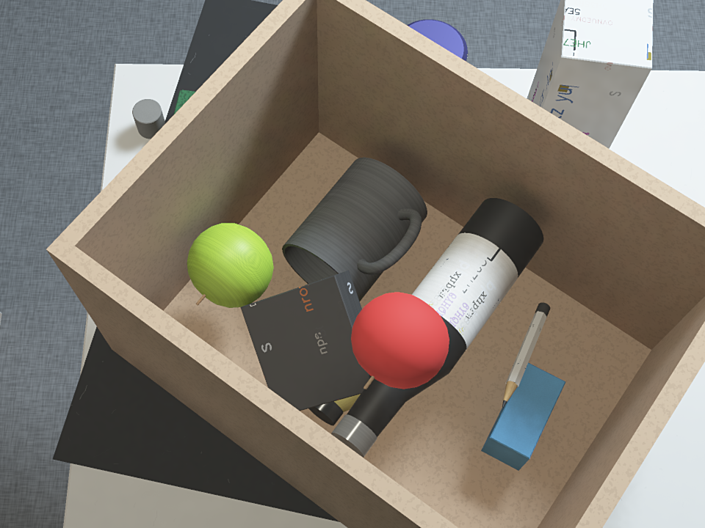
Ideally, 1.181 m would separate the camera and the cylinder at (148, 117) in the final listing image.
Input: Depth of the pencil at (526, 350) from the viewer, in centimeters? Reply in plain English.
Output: Measured from the camera, the pencil at (526, 350) is 81.3cm away.
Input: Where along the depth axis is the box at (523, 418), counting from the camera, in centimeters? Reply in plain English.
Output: The z-distance from the camera to the box at (523, 418) is 79.5cm.
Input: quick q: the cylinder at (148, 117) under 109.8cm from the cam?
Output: yes
